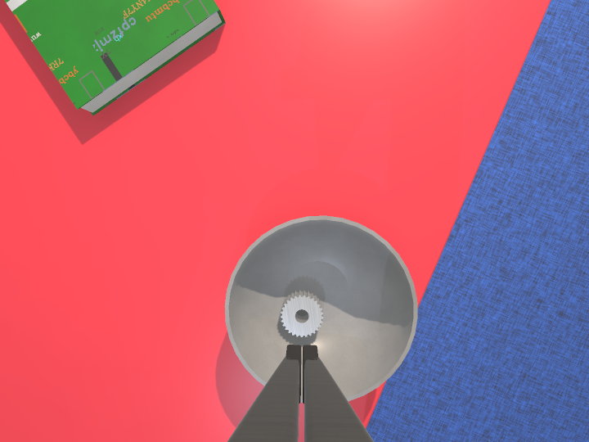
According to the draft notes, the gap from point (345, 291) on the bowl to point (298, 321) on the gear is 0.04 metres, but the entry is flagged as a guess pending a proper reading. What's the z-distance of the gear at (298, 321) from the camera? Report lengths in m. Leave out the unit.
0.29
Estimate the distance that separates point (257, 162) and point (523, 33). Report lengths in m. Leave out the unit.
0.257
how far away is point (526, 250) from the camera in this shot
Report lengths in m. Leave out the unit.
1.058
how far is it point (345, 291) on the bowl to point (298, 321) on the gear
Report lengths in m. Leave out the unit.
0.05
